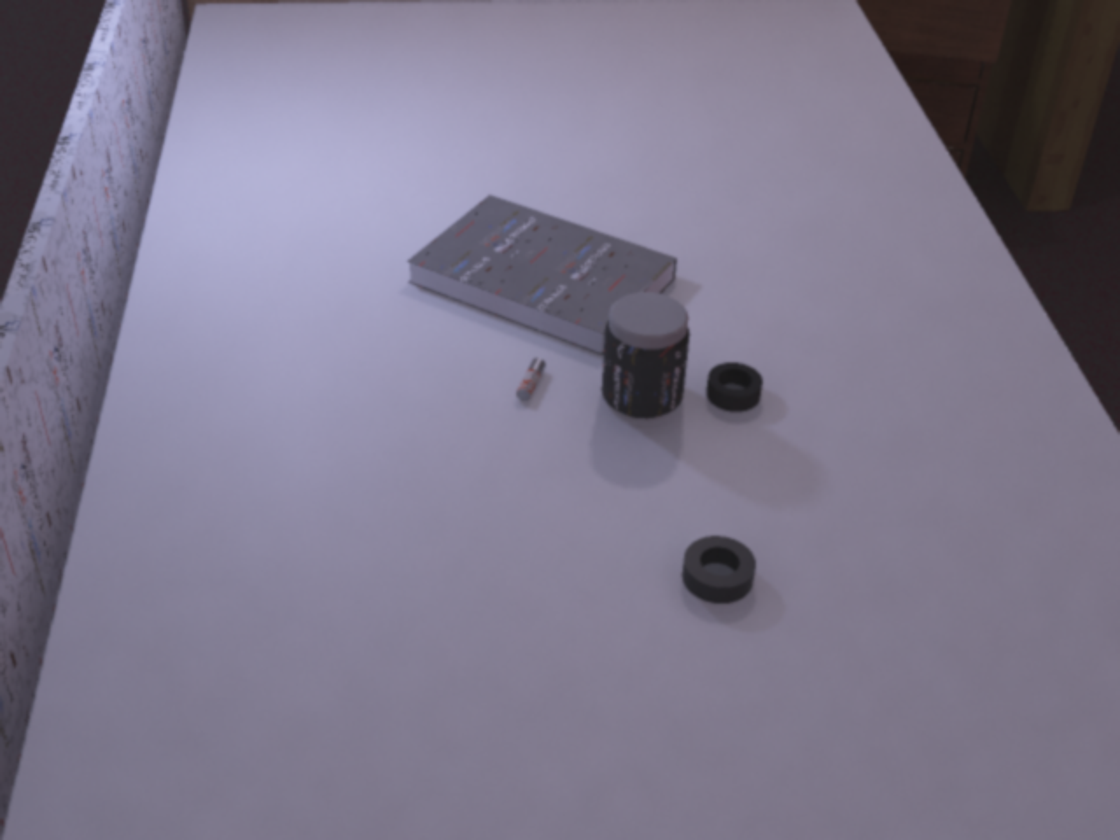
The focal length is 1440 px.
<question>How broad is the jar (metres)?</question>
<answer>0.07 m</answer>
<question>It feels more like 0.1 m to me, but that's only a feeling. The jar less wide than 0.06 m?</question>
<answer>no</answer>
